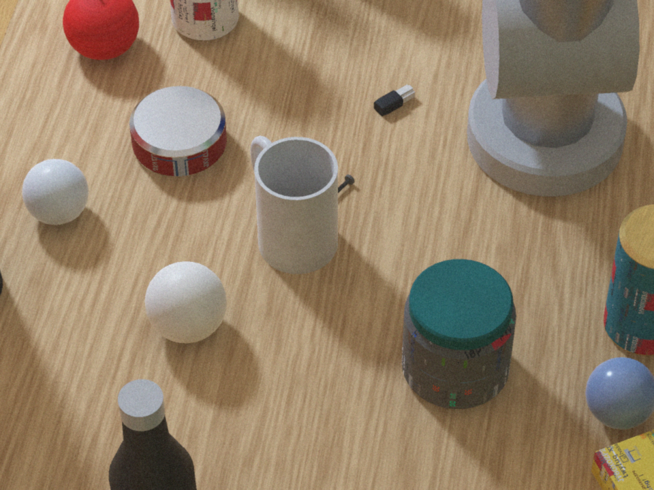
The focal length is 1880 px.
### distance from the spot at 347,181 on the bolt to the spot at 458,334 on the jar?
Roughly 0.26 m

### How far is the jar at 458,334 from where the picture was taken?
Roughly 1.44 m

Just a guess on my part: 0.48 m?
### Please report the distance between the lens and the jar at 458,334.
Roughly 1.44 m

